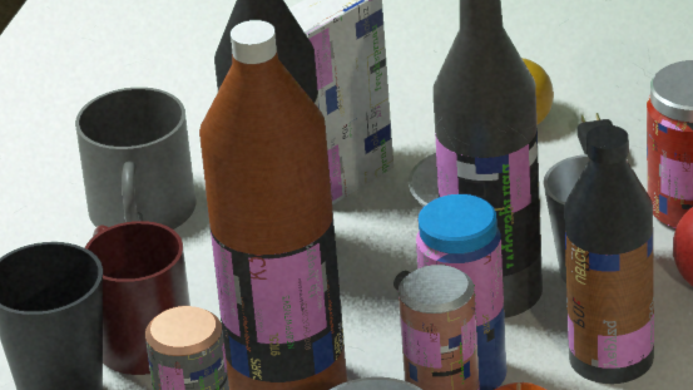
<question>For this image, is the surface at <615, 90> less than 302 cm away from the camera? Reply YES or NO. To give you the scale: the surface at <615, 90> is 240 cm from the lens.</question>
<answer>YES</answer>
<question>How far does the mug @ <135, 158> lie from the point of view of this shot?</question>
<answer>223 cm</answer>
